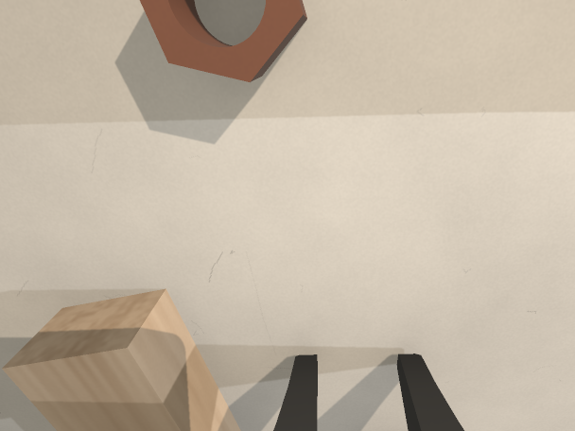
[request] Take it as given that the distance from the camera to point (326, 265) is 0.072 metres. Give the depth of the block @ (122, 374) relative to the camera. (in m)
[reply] 0.068 meters
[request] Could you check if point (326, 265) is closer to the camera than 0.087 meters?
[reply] Yes
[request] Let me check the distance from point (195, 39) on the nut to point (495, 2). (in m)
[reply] 0.043 meters
